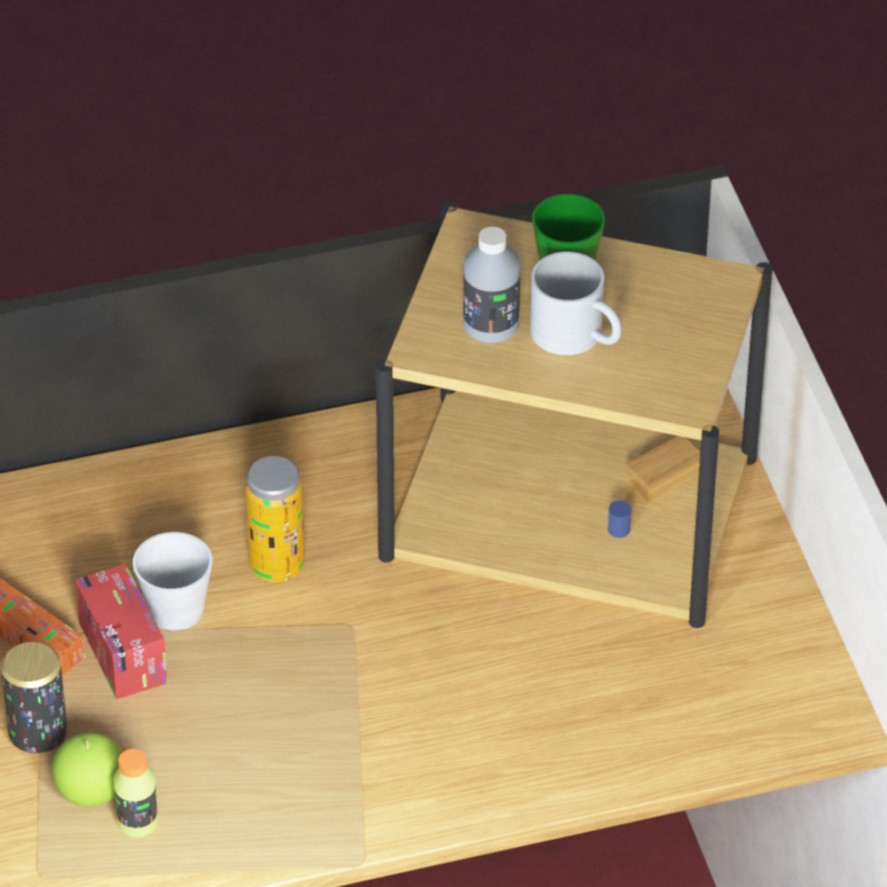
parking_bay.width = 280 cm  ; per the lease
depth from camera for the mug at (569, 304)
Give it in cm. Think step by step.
Actual size ≈ 8.5 cm
Opposite edges: (530, 313), (602, 293)
Apparent size = √((602 − 530)² + (313 − 293)²) = 75 px
Focal length ≈ 4130 px
Depth = focal length × actual size ÷ apparent size = 4130 × 8.5 ÷ 75 = 468.1 cm
